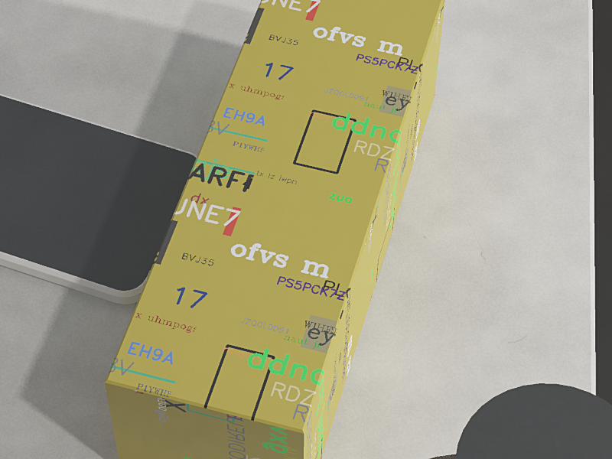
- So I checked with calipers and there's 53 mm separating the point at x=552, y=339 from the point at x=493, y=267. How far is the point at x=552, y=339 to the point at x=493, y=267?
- In the real scene, the point at x=552, y=339 and the point at x=493, y=267 are separated by 53 mm, point to point.
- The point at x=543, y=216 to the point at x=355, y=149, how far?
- A string stretched from the point at x=543, y=216 to the point at x=355, y=149 would measure 141 mm.
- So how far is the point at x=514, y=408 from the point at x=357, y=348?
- The direct distance between the point at x=514, y=408 and the point at x=357, y=348 works out to 506 mm.
